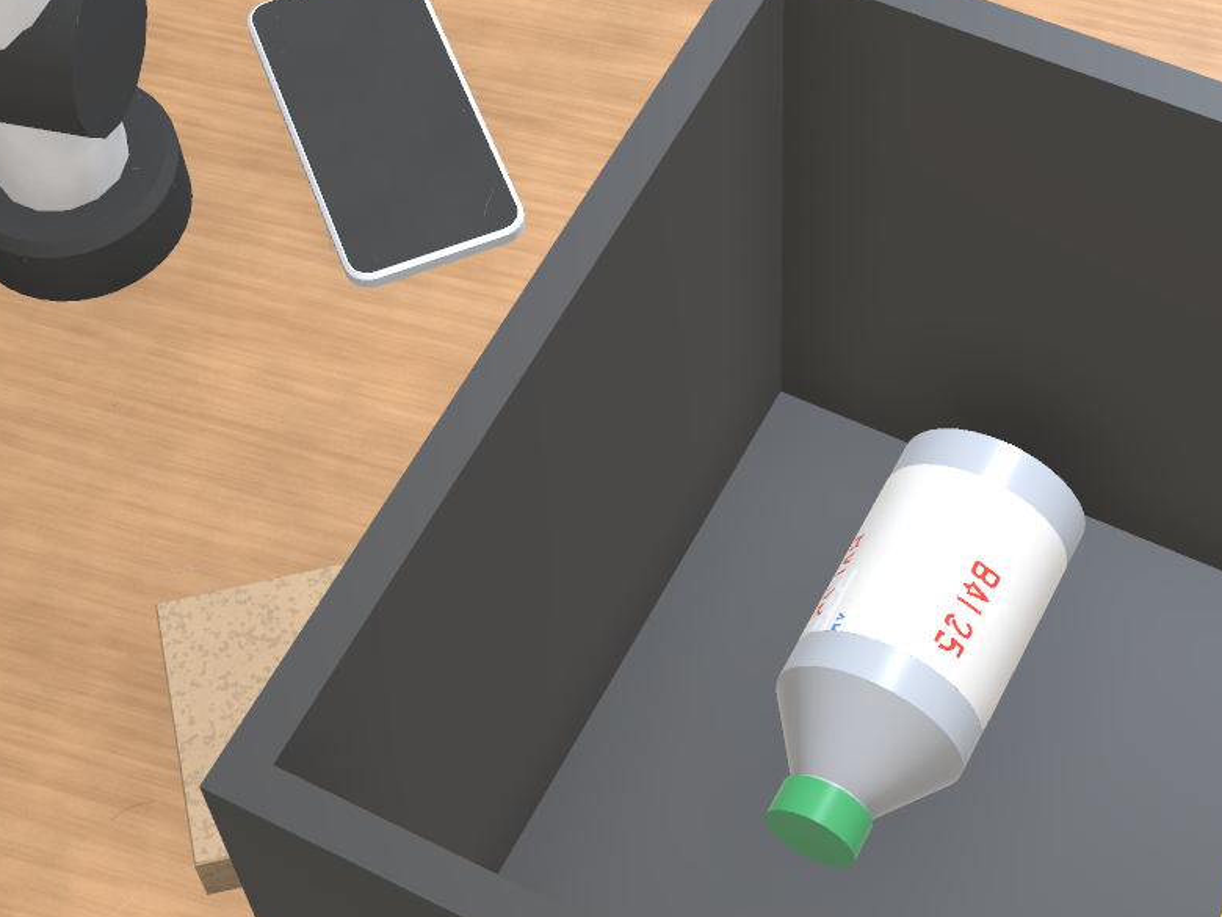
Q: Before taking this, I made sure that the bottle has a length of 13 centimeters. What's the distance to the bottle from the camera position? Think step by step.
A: Physical span ≈ 13.0 cm (your figure)
Endpoints: (801, 853), (1017, 449)
Span in pixels = √((1017 - 801)² + (853 - 449)²) = 458 px
Focal length ≈ 2680 px
Distance from the camera = focal length × physical span / span in pixels = 2680 × 13.0 / 458 = 76.1 cm
